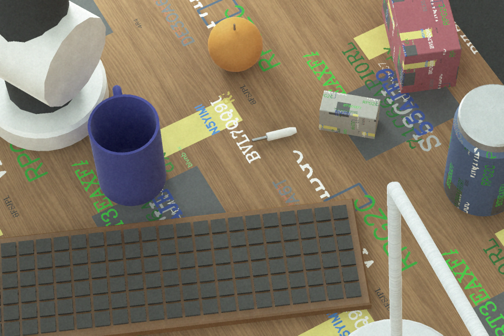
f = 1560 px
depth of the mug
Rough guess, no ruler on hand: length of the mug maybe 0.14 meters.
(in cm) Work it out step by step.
Real span ~ 13.4 cm
Edge pixels: (118, 86), (134, 205)
Span in pixels = sqrt((134 - 118)**2 + (205 - 86)**2) = 120 px
Depth = focal length * real span / span in pixels = 1560 * 13.4 / 120 = 174.2 cm
